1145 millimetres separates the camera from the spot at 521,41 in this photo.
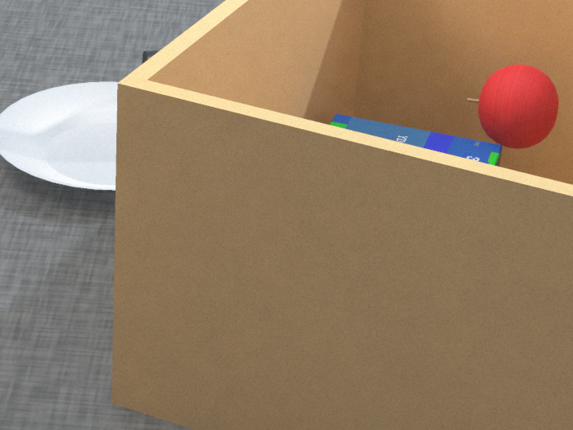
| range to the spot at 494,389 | 830 millimetres. |
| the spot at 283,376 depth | 882 millimetres. |
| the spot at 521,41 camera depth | 1145 millimetres. |
